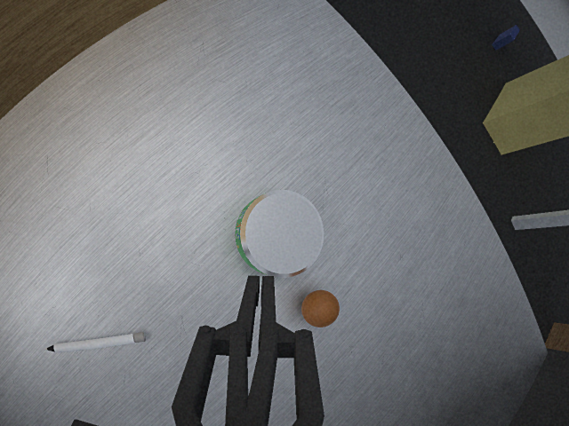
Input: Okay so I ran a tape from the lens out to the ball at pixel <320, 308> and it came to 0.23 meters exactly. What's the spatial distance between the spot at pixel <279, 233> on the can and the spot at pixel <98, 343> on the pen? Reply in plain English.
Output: Going straight from the spot at pixel <279, 233> on the can to the spot at pixel <98, 343> on the pen covers 0.157 meters.
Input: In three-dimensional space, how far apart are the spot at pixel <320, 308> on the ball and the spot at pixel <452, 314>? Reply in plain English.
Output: Going straight from the spot at pixel <320, 308> on the ball to the spot at pixel <452, 314> covers 0.184 meters.
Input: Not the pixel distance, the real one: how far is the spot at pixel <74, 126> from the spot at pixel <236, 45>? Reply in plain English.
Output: The segment joining the spot at pixel <74, 126> and the spot at pixel <236, 45> has a length of 0.155 meters.
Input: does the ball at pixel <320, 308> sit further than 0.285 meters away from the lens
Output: No.
